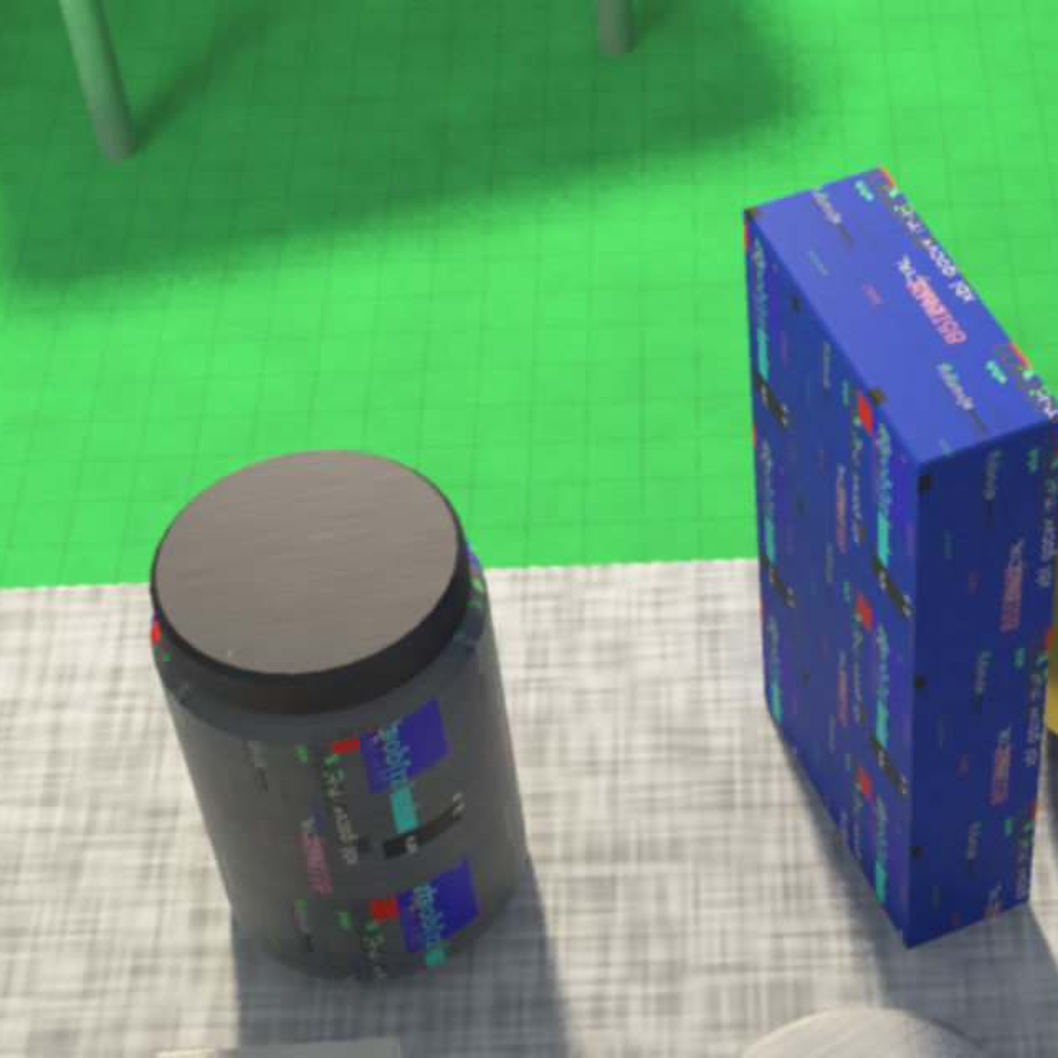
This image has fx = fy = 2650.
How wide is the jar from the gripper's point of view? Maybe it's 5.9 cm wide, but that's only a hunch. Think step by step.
Distance from the camera ≈ 64.5 cm
Opposite edges: (185, 763), (499, 666)
Size in the image = sqrt((499 - 185)^2 + (763 - 666)^2) = 329 px
Physical size = distance from the camera * size in the image / focal length = 64.5 * 329 / 2650 = 8.0 cm
